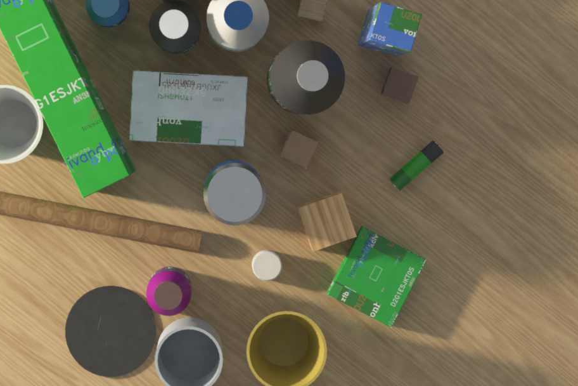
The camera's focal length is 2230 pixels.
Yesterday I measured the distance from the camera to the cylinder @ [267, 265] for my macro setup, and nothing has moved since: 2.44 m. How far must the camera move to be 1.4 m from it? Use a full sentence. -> Going by the figure you gave, it's 1.04 m.
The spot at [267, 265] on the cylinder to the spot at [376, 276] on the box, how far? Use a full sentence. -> The direct distance between the spot at [267, 265] on the cylinder and the spot at [376, 276] on the box works out to 0.12 m.
